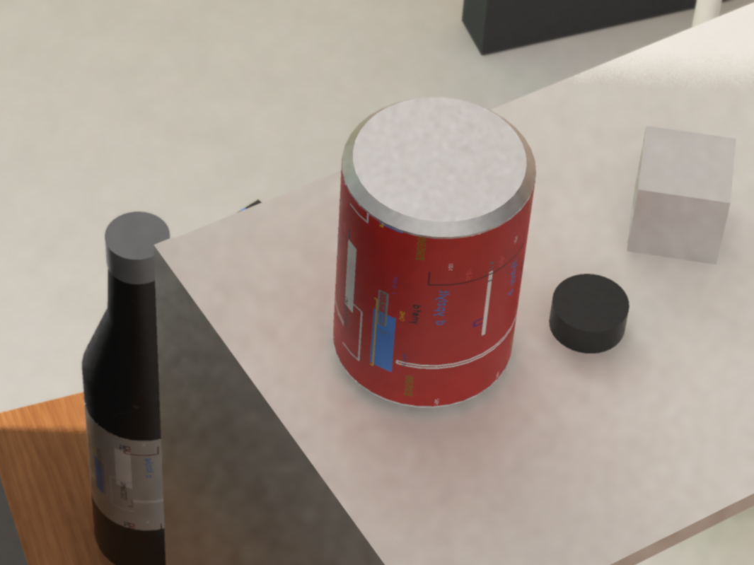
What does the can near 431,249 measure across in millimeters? 72 mm
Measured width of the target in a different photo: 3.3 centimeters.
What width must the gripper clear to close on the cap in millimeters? 31 mm
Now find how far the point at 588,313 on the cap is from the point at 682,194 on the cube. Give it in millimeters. 65 mm
